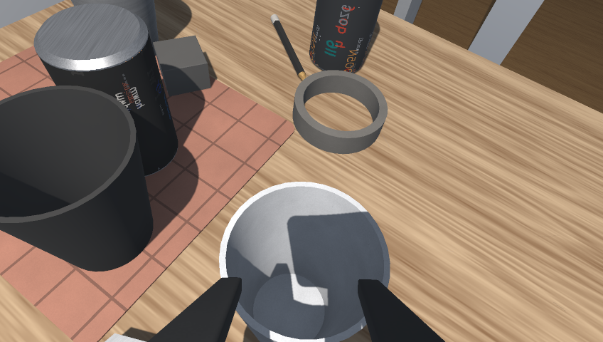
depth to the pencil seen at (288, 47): 0.42 m
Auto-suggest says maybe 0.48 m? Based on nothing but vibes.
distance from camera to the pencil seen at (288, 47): 0.42 m
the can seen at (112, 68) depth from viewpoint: 0.217 m
